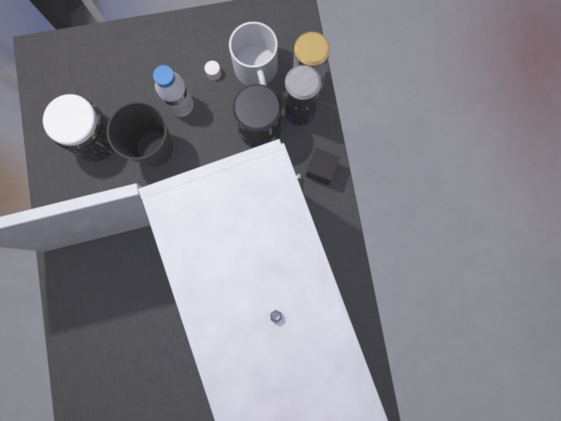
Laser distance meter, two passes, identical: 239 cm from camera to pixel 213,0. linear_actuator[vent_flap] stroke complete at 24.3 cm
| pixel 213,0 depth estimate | 239 cm |
